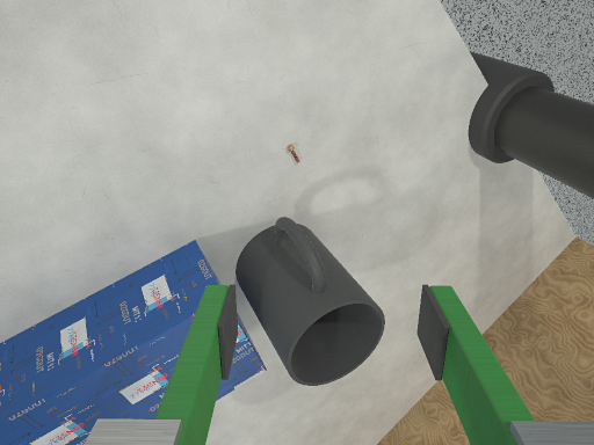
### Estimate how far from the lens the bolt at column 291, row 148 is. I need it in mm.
Around 347 mm.

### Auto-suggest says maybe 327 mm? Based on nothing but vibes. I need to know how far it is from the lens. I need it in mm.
Approximately 347 mm.

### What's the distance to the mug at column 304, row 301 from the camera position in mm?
It's roughly 313 mm from the lens.

